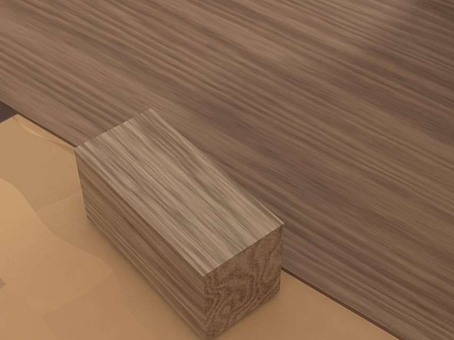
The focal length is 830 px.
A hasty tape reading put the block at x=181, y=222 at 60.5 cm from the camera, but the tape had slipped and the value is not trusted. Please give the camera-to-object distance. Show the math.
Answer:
Actual size ≈ 8.2 cm
Edge pixels: (103, 133), (263, 302)
Apparent size = √((263 − 103)² + (302 − 133)²) = 233 px
Depth = focal length × actual size ÷ apparent size = 830 × 8.2 ÷ 233 = 29.2 cm
